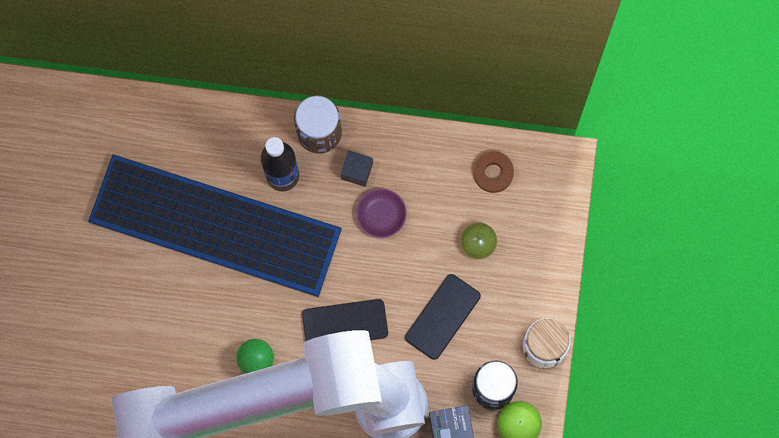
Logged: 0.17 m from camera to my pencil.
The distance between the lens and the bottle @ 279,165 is 3.48 m.
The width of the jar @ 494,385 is 0.07 m.
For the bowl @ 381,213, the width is 0.09 m.
